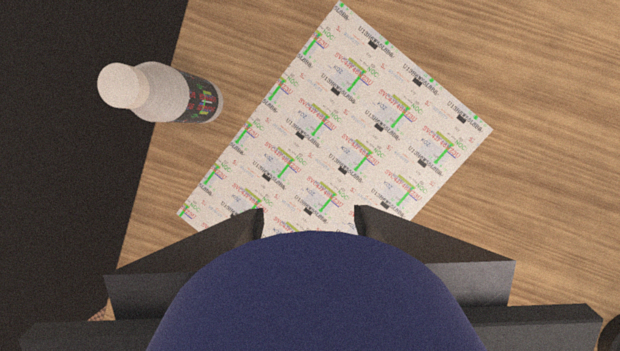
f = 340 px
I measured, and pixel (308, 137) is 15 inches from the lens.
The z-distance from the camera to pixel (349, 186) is 15.2 inches.
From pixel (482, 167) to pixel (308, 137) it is 7.5 inches.
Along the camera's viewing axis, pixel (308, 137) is 15 inches out.
